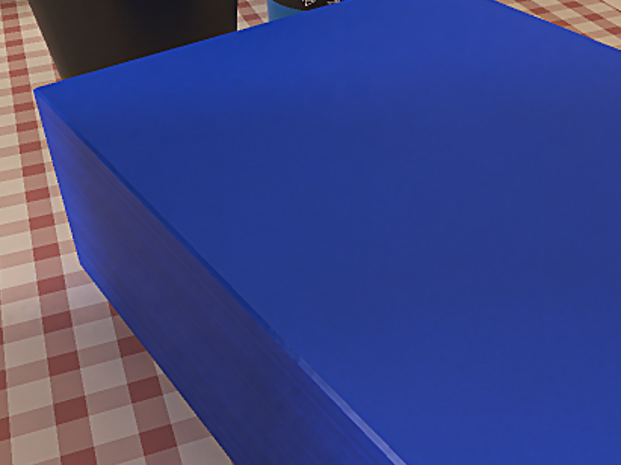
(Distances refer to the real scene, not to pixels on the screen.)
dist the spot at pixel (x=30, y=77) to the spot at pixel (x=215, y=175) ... 21.4 centimetres.
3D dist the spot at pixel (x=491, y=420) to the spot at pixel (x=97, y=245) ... 13.4 centimetres.
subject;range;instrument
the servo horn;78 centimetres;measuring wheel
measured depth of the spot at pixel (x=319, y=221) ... 17.1 centimetres.
